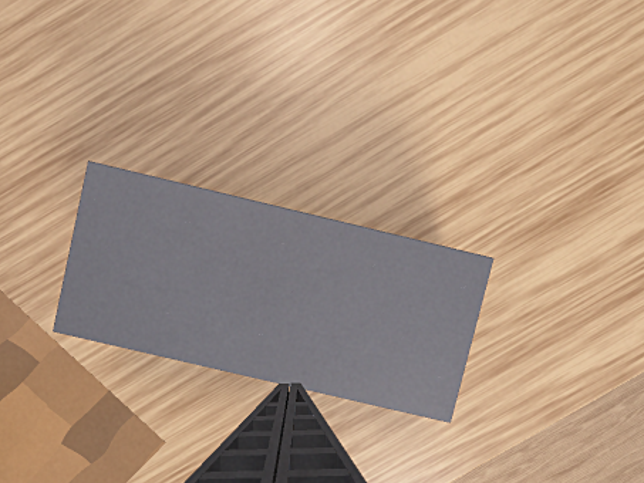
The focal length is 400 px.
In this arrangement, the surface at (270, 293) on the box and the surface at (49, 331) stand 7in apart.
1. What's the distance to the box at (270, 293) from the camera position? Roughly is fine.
7in.
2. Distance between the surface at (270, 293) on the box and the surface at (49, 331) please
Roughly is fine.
7in.
